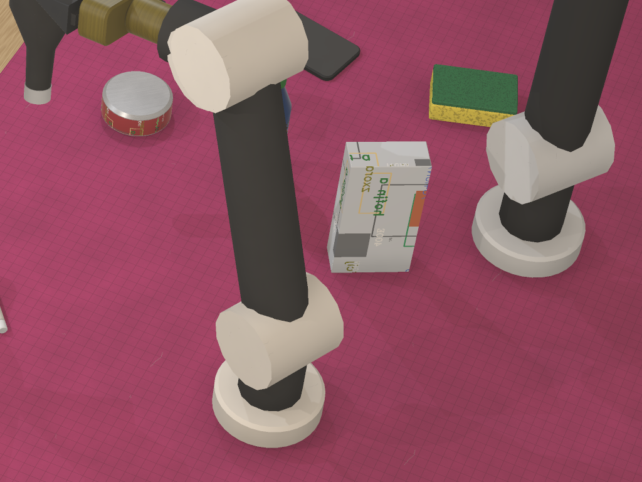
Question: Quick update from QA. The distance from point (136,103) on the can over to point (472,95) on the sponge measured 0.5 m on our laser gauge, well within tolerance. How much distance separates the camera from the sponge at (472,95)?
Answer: Roughly 3.56 m.

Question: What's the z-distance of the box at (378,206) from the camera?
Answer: Roughly 3.25 m.

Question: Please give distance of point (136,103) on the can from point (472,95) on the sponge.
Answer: 0.5 m.

